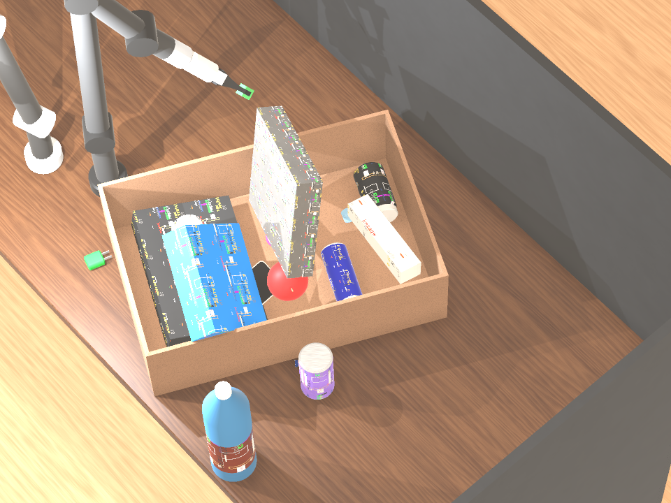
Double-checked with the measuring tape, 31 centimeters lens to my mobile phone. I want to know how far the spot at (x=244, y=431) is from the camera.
~417 centimeters
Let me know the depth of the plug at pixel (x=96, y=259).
~456 centimeters
